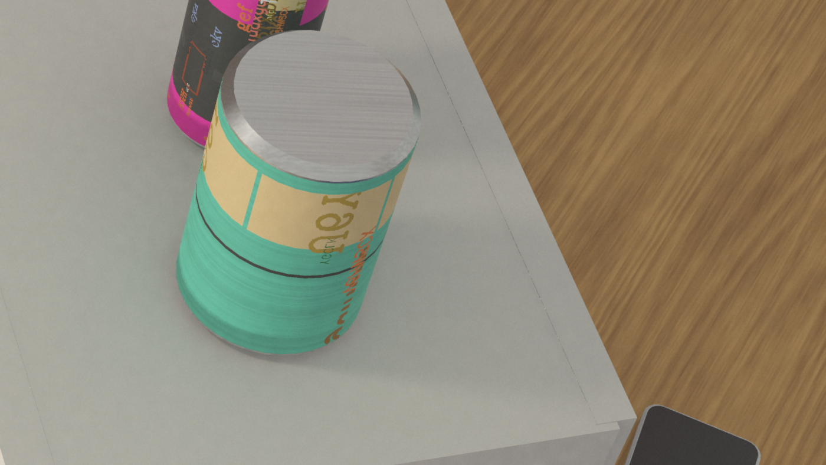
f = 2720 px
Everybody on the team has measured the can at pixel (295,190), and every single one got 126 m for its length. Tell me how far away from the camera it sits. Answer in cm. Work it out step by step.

126 m can't be right, so I'll go by the picture.
Actual span: about 12.6 cm
Edges: (258, 352), (338, 34)
Span in pixels = sqrt((338 - 258)^2 + (352 - 34)^2) = 328 px
Distance = focal length * actual span / span in pixels = 2720 * 12.6 / 328 = 104.5 cm
